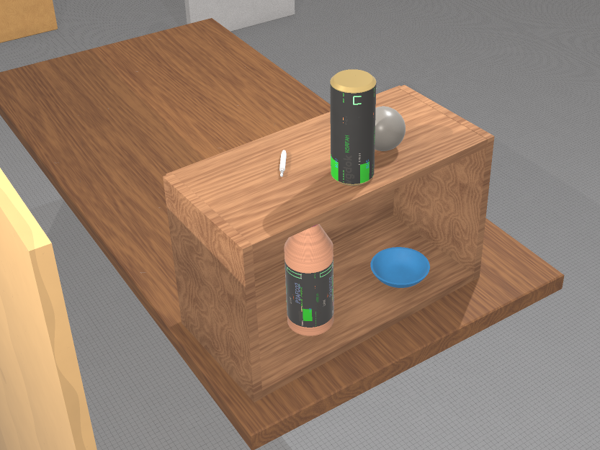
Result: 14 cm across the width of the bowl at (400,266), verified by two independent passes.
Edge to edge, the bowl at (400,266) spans 14 cm.
